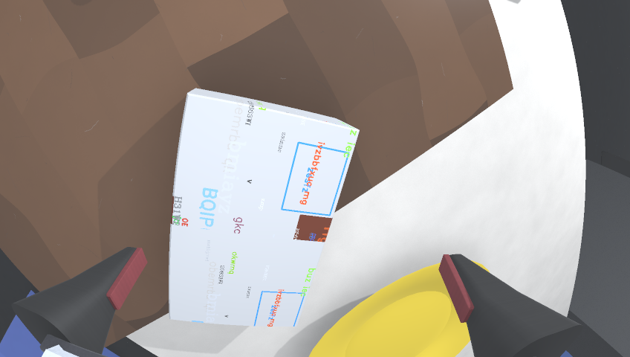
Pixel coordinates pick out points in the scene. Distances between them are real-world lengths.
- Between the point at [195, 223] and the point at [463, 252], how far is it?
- roughly 23.8 centimetres
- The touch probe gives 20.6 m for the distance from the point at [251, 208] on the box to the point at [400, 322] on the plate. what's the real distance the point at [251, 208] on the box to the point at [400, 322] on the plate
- It looks closer to 20.6 centimetres, so I'd double-check that 20.6 m.
